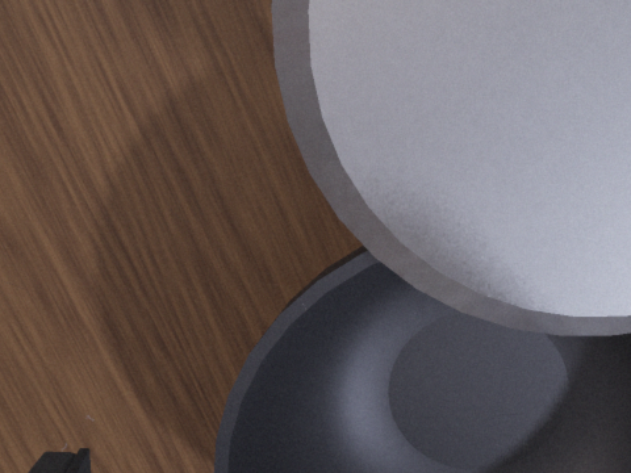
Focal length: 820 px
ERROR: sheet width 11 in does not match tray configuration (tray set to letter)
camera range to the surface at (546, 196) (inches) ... 3.1
